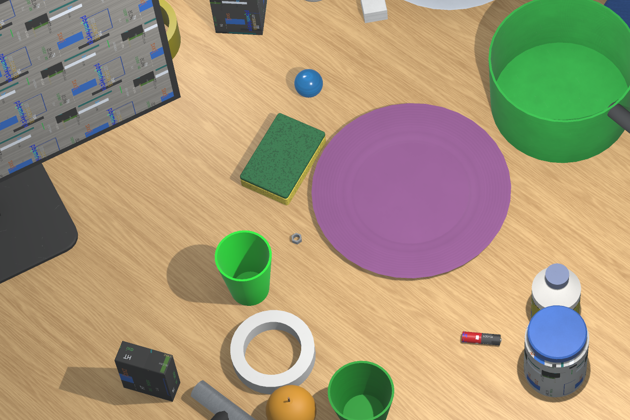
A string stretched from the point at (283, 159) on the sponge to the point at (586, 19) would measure 0.5 metres.
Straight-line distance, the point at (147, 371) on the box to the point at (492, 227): 0.5 metres.
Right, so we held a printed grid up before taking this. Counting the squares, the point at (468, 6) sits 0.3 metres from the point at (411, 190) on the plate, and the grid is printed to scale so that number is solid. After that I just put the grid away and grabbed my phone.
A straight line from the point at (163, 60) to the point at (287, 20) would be 0.3 metres long.
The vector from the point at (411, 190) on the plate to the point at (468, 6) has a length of 0.3 metres.
